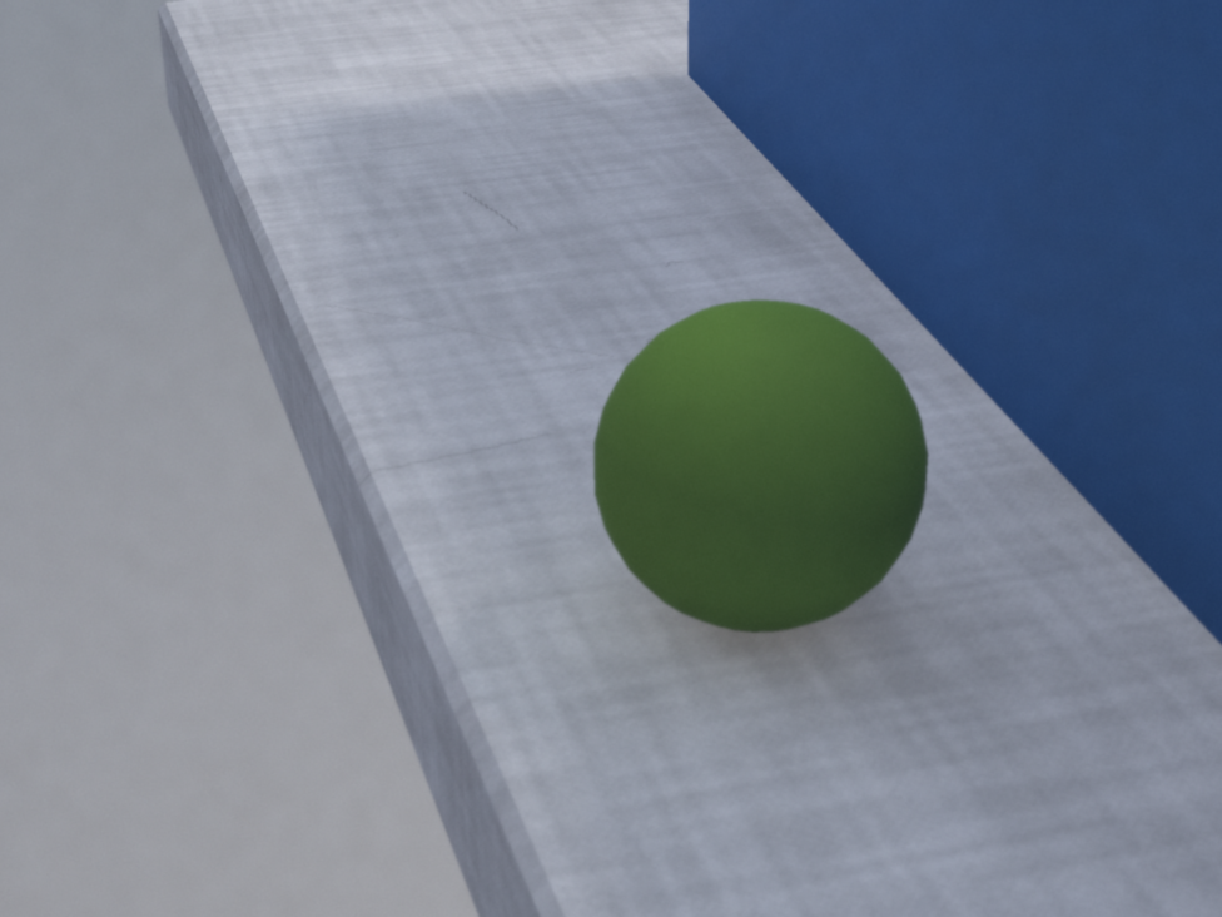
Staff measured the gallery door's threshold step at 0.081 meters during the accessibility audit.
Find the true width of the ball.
It measures about 0.041 meters.
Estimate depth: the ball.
Looks like 0.258 meters.
